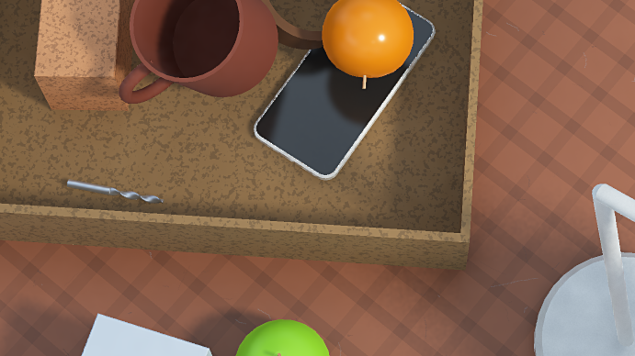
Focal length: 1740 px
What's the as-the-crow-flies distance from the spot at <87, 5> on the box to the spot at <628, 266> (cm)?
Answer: 46 centimetres
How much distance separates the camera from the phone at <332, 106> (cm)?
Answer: 137 centimetres
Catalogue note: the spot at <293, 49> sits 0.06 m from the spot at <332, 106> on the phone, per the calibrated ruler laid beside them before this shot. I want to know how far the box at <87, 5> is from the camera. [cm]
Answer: 129 centimetres
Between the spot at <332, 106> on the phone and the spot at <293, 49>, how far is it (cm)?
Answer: 6 centimetres
